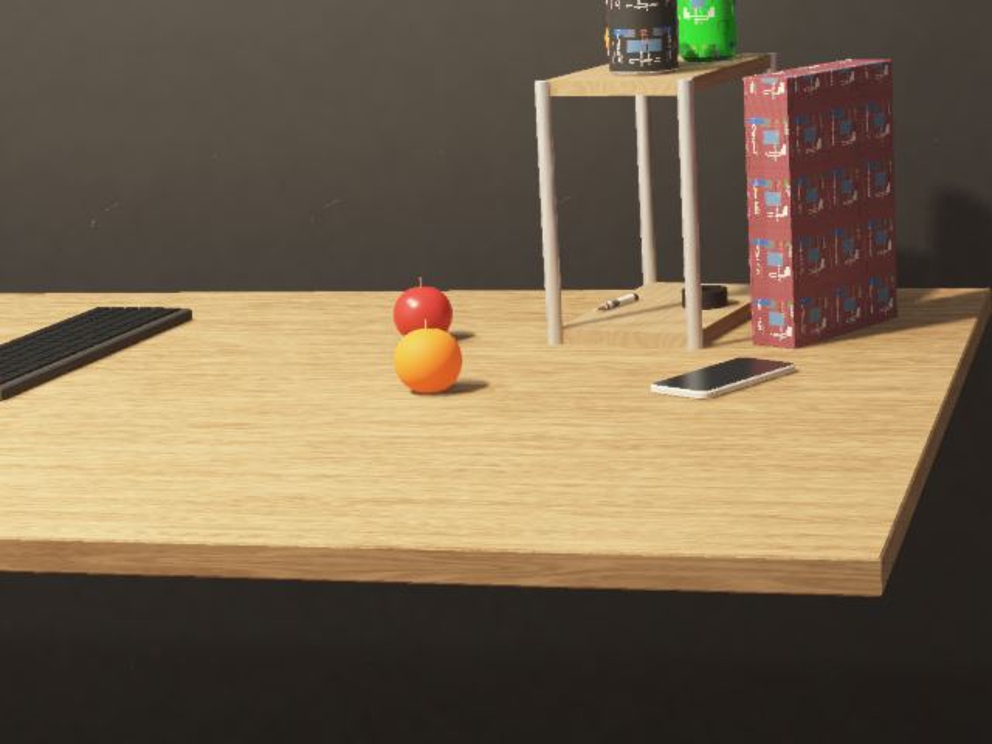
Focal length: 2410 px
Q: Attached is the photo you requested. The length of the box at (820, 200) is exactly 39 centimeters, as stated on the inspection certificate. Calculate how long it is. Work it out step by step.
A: Physical size ≈ 39.0 cm, as given
Answer: 39.0 cm
